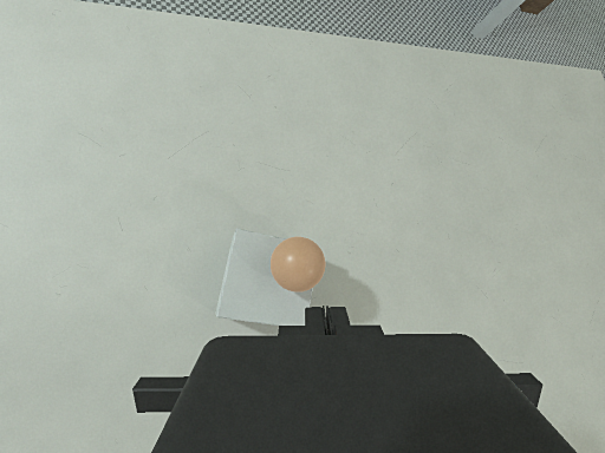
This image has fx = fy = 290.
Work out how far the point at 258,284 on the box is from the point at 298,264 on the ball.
About 4.6 centimetres.
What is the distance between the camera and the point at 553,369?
About 33.8 centimetres.
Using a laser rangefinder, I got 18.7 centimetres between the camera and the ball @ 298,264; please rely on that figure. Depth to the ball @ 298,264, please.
18.7 centimetres.
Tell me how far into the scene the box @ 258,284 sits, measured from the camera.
About 21.5 centimetres.
